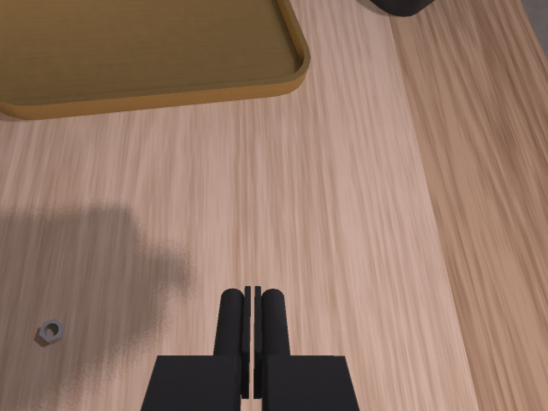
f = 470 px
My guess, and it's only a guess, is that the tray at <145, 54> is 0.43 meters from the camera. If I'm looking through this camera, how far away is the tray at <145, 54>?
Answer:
0.314 meters
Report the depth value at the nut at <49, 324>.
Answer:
0.225 meters
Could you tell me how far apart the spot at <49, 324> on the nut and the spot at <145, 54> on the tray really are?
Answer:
0.182 meters
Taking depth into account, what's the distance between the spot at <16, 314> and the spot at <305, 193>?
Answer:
0.168 meters
